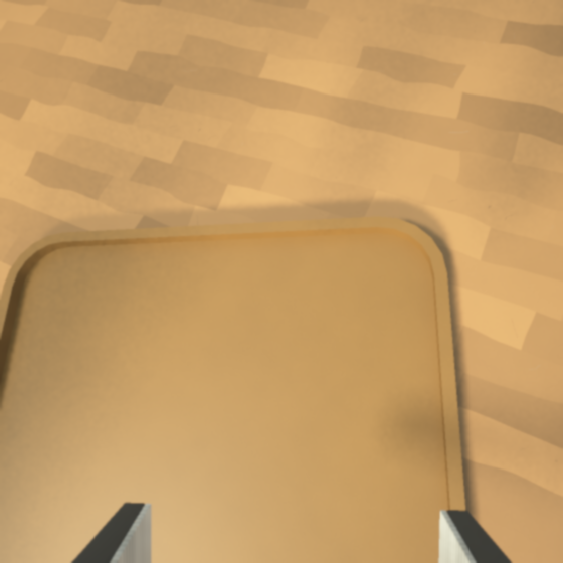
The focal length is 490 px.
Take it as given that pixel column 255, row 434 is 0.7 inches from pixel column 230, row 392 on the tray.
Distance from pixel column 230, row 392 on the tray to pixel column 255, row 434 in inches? 0.7 inches
